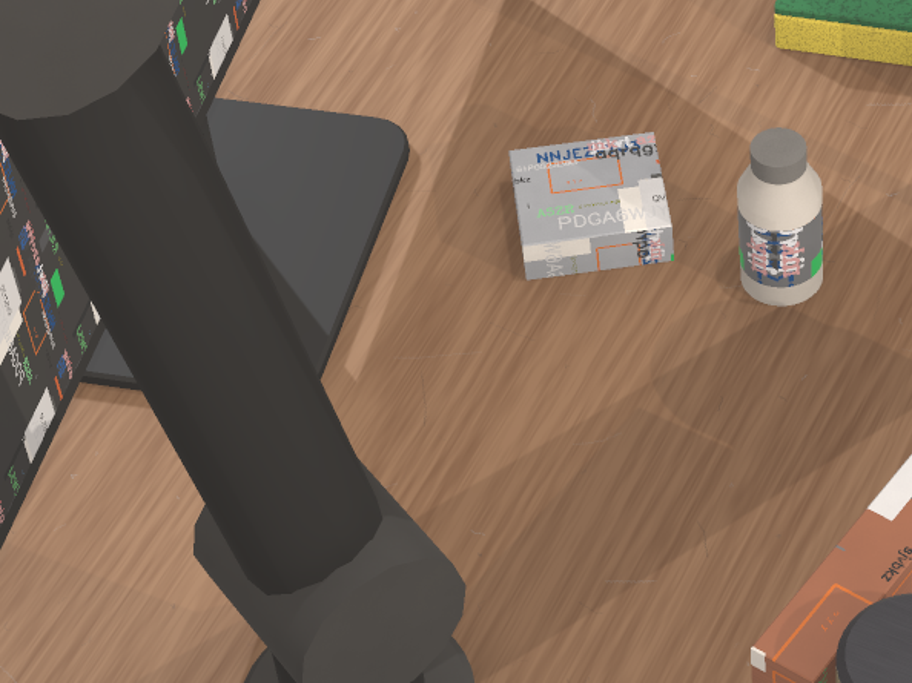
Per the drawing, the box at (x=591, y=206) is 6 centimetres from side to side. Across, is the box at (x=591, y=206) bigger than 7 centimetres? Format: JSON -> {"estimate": false}
